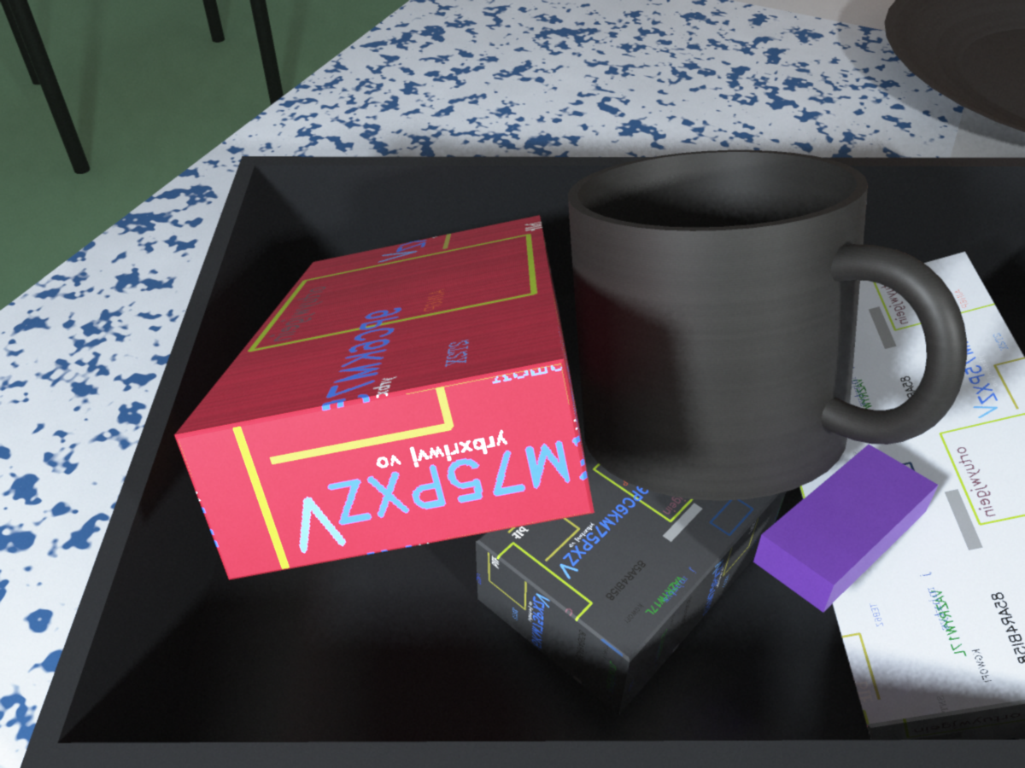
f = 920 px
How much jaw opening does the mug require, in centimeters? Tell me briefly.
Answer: 10.8cm, roughly.
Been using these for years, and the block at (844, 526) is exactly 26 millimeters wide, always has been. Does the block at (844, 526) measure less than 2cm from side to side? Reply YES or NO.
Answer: NO
